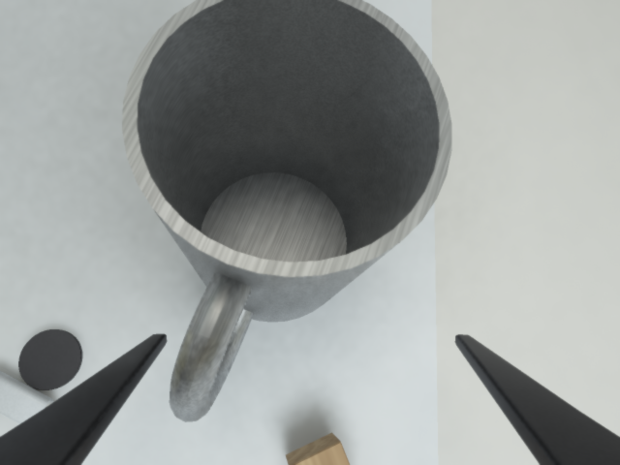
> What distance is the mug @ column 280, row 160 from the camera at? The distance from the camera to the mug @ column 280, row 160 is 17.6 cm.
17.6 cm
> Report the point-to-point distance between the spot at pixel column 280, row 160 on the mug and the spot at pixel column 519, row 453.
~14.5 cm
